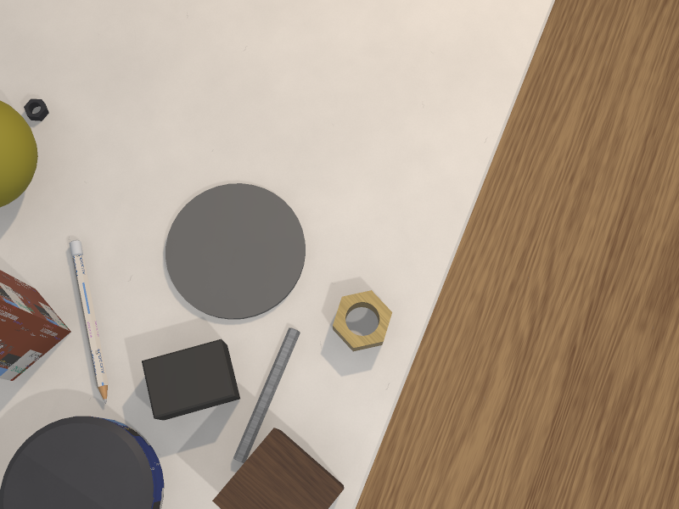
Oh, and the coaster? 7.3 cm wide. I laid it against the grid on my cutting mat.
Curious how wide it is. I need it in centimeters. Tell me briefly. It's 7.3 cm, as stated.
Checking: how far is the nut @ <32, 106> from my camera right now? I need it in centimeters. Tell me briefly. 42.2 cm.
